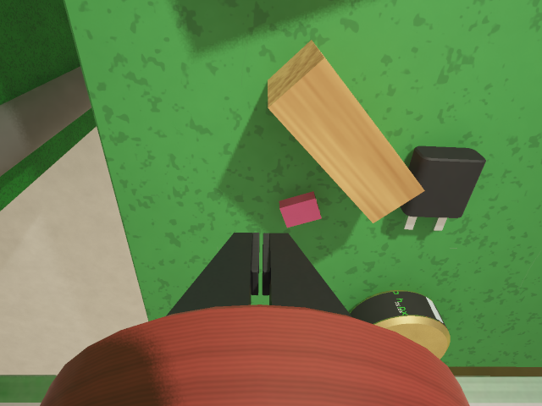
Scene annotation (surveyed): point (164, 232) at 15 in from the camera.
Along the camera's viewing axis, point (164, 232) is 15 in out.
